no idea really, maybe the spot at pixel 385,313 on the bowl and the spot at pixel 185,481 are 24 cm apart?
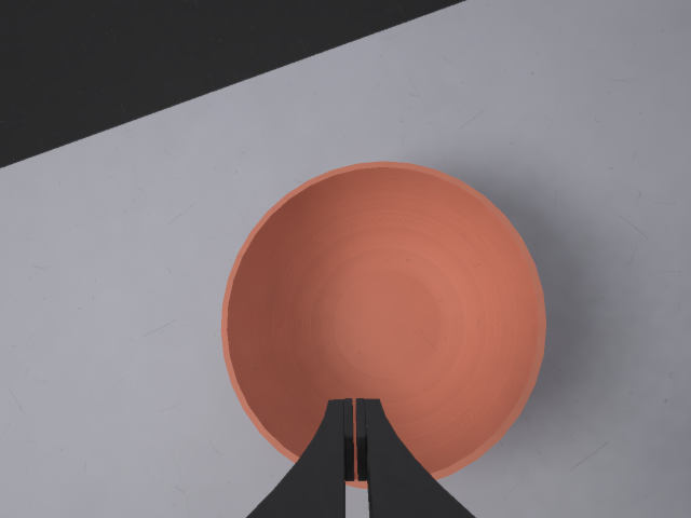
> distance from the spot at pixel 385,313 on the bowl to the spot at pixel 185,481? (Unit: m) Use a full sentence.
The distance from the spot at pixel 385,313 on the bowl to the spot at pixel 185,481 is 0.144 m.
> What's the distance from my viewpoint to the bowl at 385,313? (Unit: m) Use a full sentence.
Relative to the camera, the bowl at 385,313 sits at a depth of 0.26 m.
